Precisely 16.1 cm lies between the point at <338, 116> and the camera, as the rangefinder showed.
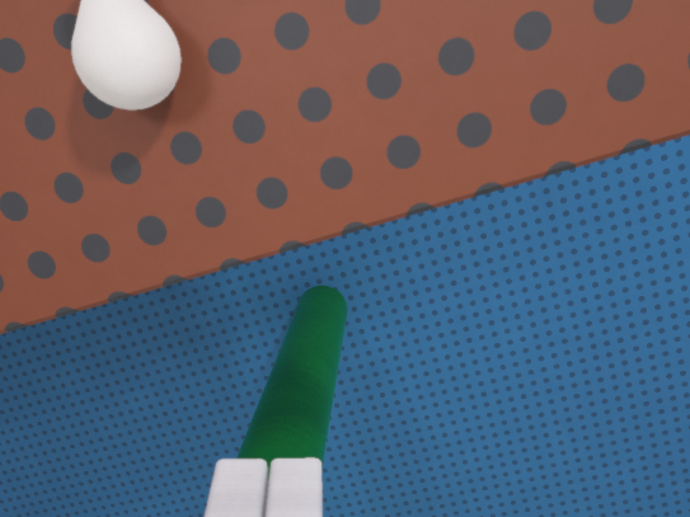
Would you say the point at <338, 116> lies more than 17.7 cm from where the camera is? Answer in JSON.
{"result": false}
